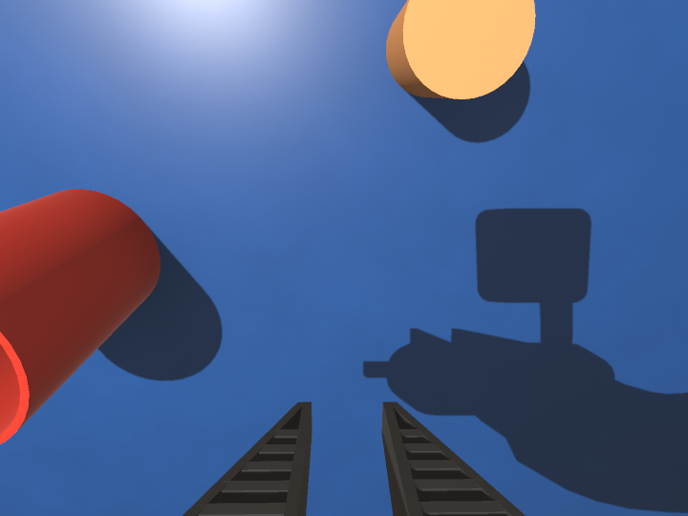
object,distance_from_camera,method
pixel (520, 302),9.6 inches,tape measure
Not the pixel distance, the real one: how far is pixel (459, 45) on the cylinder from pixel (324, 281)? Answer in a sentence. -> Pixel (459, 45) on the cylinder and pixel (324, 281) are 5.6 inches apart.
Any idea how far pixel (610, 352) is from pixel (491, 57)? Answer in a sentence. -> The distance from pixel (610, 352) to pixel (491, 57) is 8.2 inches.
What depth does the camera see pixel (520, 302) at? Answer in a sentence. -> Pixel (520, 302) sits 9.6 inches from the camera.
